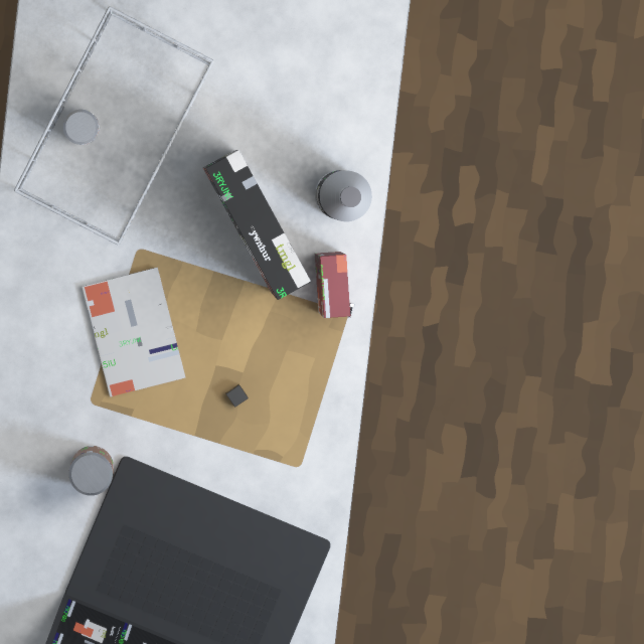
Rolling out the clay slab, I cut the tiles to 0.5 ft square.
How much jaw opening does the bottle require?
0.3 ft.

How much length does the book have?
0.6 ft.

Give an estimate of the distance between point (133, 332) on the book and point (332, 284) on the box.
1.1 ft.

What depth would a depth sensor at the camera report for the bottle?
15.6 ft.

